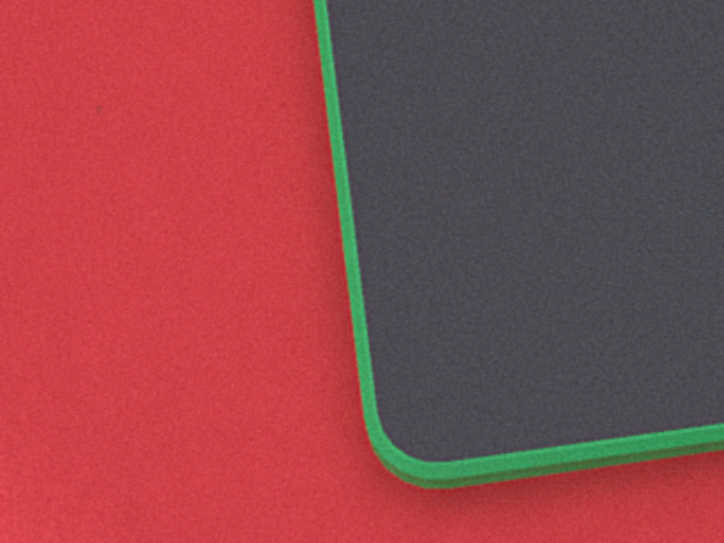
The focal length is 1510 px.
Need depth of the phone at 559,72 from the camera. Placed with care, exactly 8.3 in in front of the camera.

8.3 in.

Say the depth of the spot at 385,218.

8 in.

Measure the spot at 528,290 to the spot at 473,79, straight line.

1.3 in.

